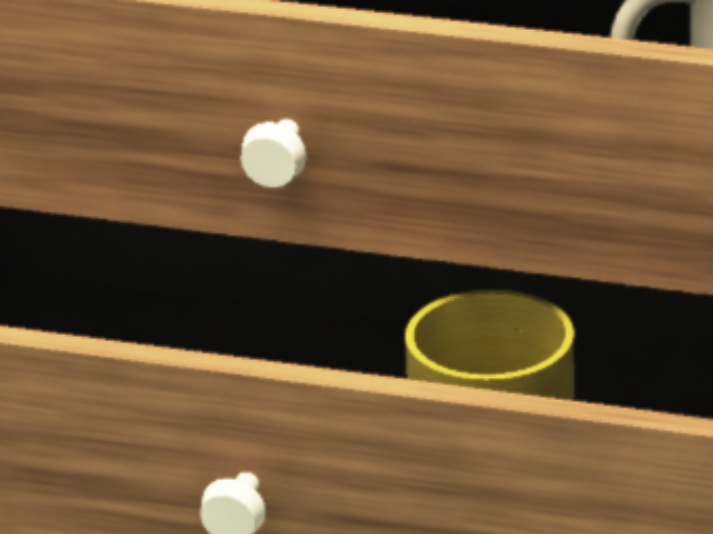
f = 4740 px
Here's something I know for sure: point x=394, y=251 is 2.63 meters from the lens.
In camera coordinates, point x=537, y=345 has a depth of 2.65 meters.
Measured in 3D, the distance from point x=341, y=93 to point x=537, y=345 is 0.19 meters.
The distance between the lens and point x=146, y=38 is 2.61 meters.
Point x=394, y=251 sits 2.63 meters from the camera.
